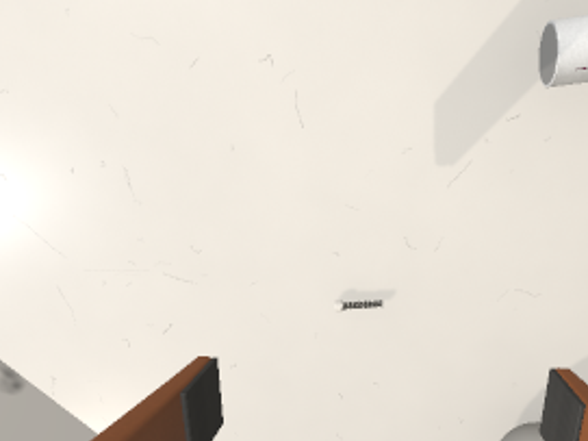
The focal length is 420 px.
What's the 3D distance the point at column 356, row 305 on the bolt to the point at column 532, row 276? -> Approximately 71 mm
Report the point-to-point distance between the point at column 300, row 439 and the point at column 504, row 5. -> Approximately 190 mm
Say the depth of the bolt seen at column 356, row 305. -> Approximately 163 mm
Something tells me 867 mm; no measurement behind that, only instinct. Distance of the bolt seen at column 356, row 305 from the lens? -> Approximately 163 mm
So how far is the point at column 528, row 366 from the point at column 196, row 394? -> Approximately 132 mm
